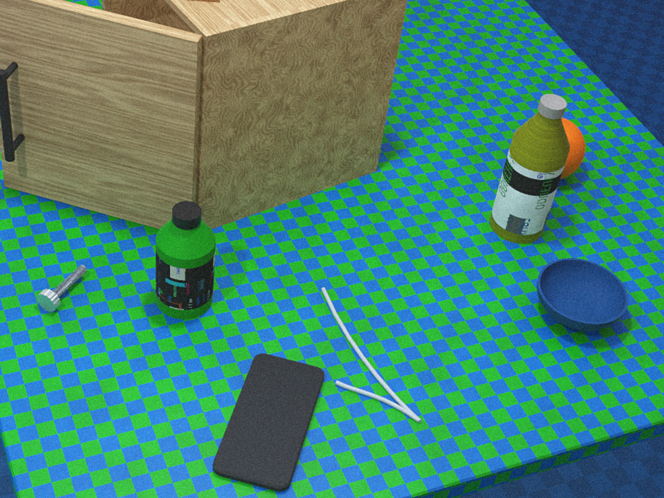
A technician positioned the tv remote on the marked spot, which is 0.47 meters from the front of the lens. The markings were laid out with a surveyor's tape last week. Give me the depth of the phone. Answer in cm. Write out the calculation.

Actual span ≈ 7.6 cm
Edge pixels: (233, 410), (306, 433)
Span in the image = sqrt((306 - 233)^2 + (433 - 410)^2) = 77 px
Focal length ≈ 1120 px
Distance = focal length * actual span / span in the image = 1120 * 7.6 / 77 = 110.5 cm
